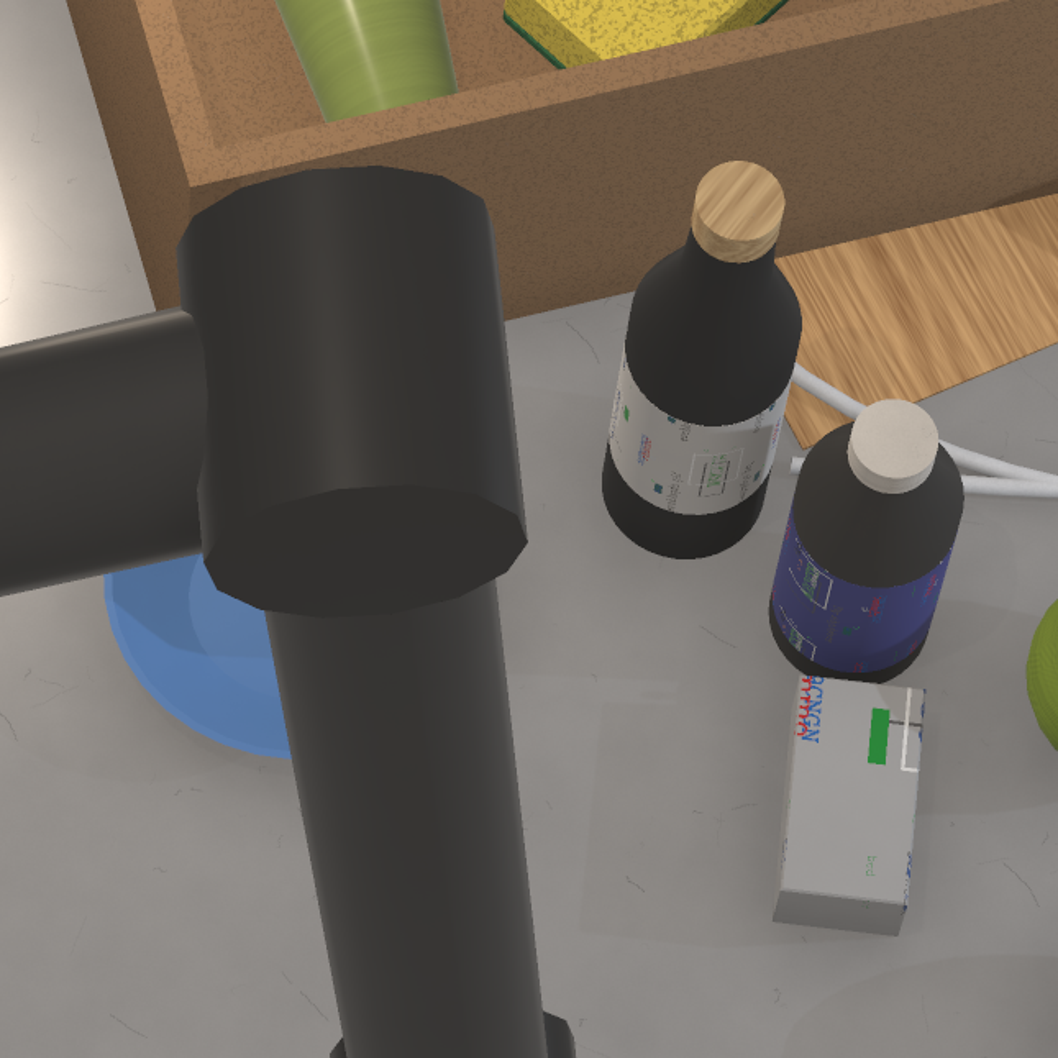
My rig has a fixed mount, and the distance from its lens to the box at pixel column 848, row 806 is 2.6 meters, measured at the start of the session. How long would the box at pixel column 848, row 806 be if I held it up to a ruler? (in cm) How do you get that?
Depth = 260.0 cm (your figure)
Endpoints: (838, 929), (861, 682)
Size in the image = √((861 − 838)² + (929 − 682)²) = 248 px
Focal length ≈ 7300 px
True size = depth × size in the image ÷ focal length = 260.0 × 248 ÷ 7300 = 8.8 cm
